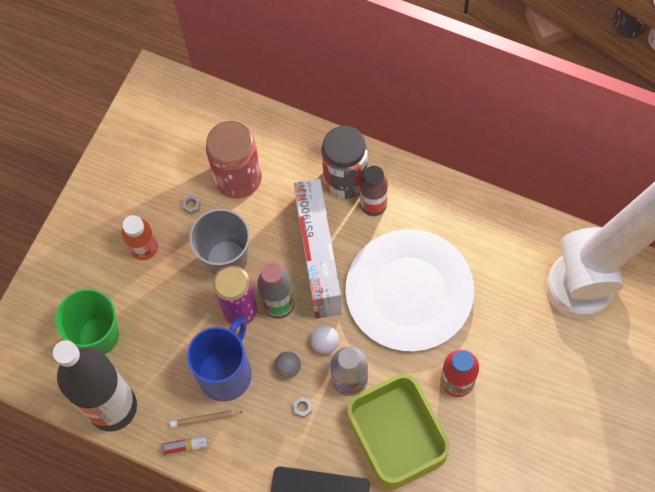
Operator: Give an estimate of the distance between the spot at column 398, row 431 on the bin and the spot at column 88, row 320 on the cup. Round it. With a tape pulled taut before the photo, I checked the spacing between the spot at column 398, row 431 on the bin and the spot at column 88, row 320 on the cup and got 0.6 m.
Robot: 0.6 m
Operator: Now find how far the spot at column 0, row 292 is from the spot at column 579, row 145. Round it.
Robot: 1.8 m
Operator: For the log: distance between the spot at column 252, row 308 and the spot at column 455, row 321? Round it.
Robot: 0.4 m
